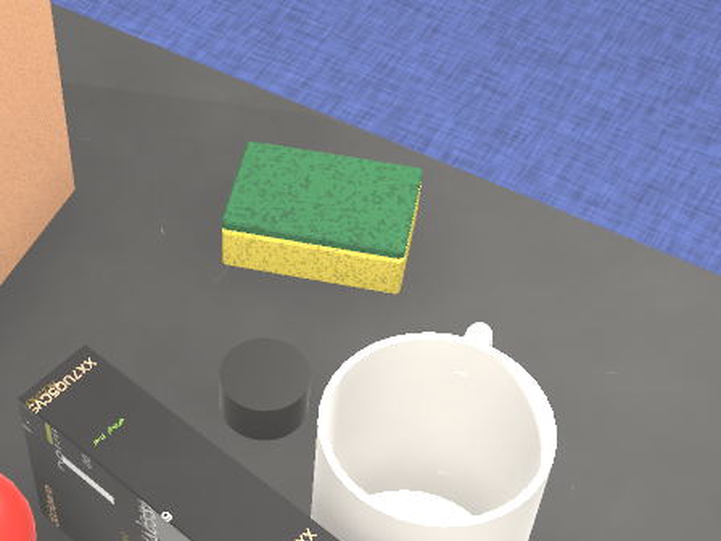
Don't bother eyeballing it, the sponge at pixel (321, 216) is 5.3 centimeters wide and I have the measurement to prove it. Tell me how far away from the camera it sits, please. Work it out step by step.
Actual span: about 5.3 cm (given)
Edge pixels: (308, 277), (330, 155)
Span in the image = sqrt((330 - 308)^2 + (277 - 155)^2) = 124 px
Focal length: about 1430 px
Distance = focal length * actual span / span in the image = 1430 * 5.3 / 124 = 61.1 cm
